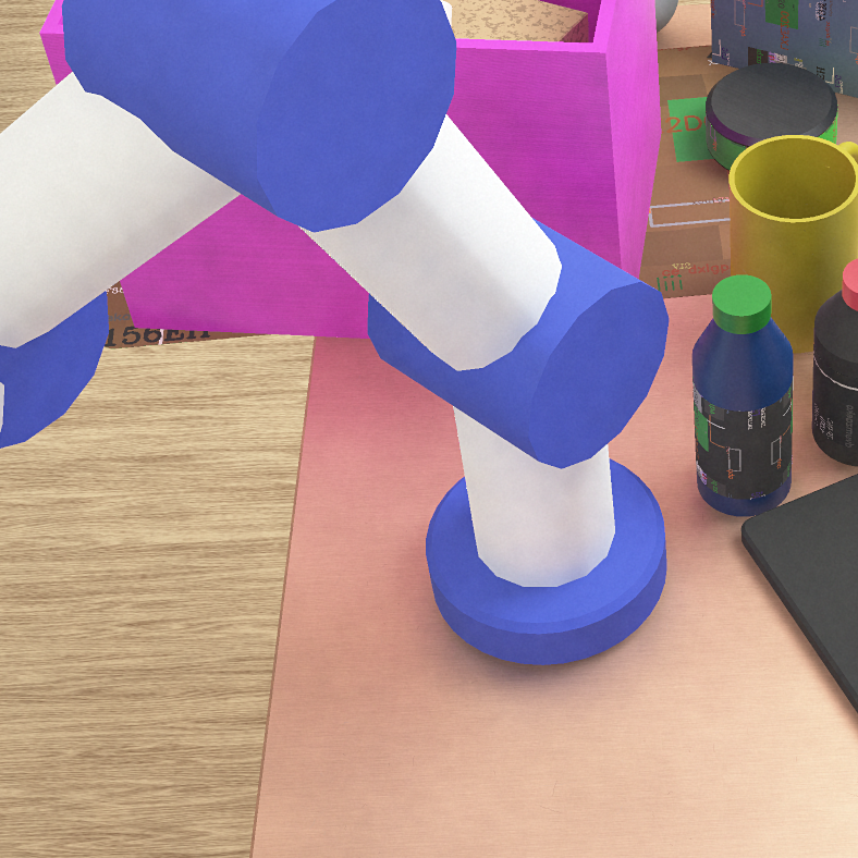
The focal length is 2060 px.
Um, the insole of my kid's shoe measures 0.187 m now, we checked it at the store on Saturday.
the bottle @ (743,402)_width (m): 0.051
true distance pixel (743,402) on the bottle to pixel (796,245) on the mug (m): 0.128
